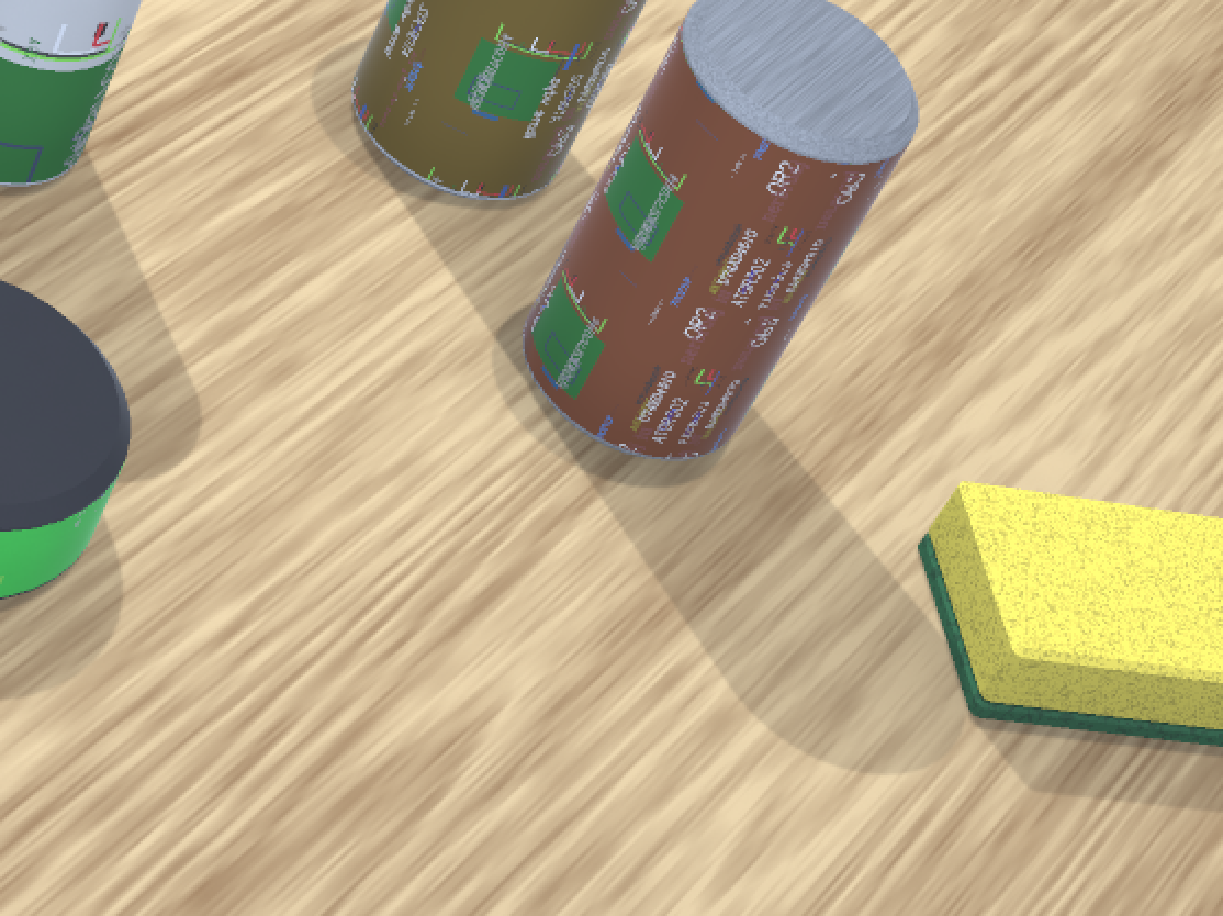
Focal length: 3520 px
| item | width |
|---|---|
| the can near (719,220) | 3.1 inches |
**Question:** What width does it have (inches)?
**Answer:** 3.1 inches

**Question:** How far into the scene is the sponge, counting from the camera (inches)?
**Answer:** 45.7 inches

